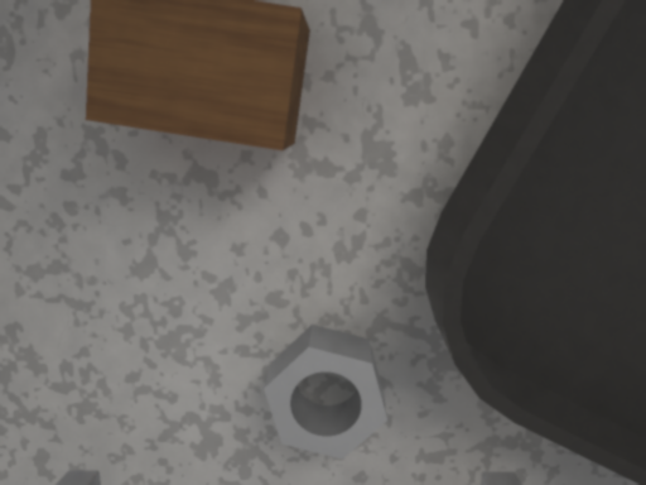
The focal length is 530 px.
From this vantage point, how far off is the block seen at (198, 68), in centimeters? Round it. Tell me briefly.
About 14 cm.
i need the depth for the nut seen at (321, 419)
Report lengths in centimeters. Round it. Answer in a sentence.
That's 20 cm.
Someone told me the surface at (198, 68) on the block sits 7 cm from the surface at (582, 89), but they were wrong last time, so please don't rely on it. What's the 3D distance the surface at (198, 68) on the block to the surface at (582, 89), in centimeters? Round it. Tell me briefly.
roughly 12 cm
